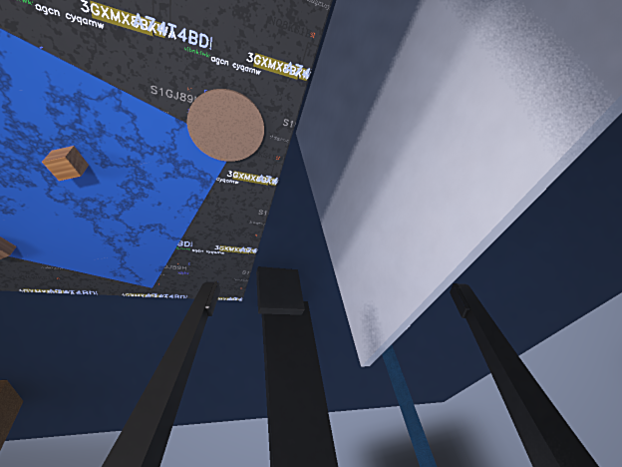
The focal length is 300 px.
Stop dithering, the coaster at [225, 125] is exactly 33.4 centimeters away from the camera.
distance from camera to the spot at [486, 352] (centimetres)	9.9
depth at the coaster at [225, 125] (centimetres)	33.4
